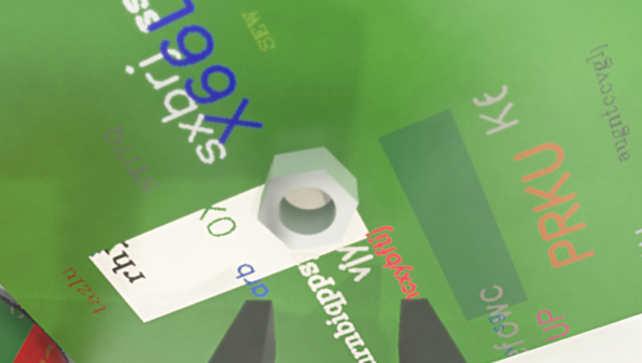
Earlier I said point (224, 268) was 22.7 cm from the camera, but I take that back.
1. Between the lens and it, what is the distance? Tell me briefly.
The camera is 13.1 cm from point (224, 268).
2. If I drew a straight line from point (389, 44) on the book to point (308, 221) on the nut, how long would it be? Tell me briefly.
Close to 3.6 cm.
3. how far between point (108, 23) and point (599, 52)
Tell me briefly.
Roughly 8.3 cm in a straight line.
